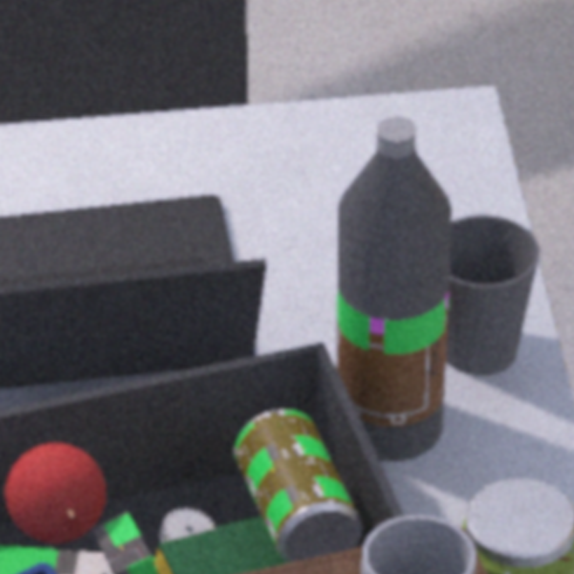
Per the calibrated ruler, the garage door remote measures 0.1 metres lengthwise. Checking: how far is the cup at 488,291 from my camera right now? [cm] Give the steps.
Physical size ≈ 13.0 cm
Edge pixels: (489, 374), (495, 217)
Size in pixels = √((495 − 489)² + (374 − 217)²) = 157 px
Focal length ≈ 3390 px
Distance = focal length × physical size / size in pixels = 3390 × 13.0 / 157 = 280.7 cm
